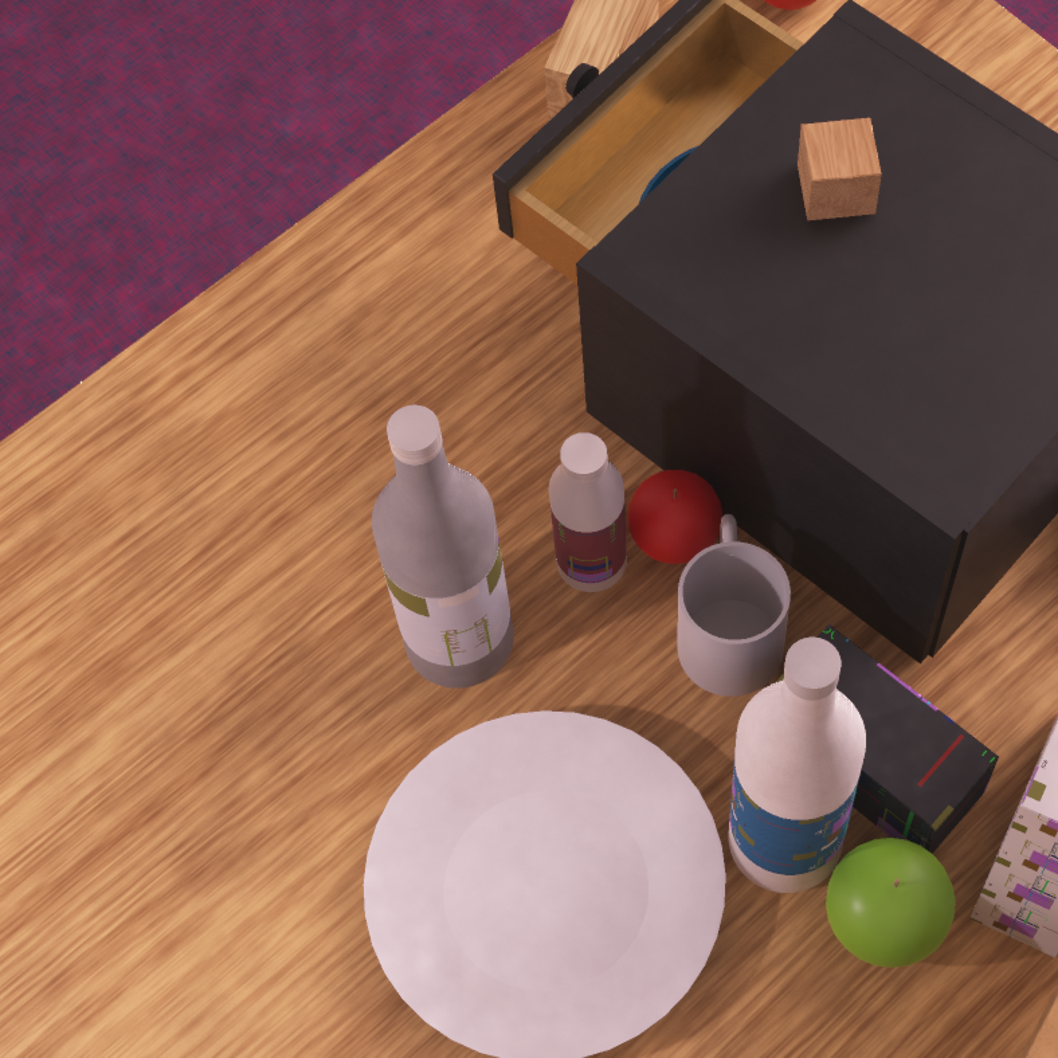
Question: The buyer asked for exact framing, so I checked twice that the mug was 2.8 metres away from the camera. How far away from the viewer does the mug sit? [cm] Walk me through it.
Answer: Depth = 280.0 cm (your figure)
Answer: 280.0 cm
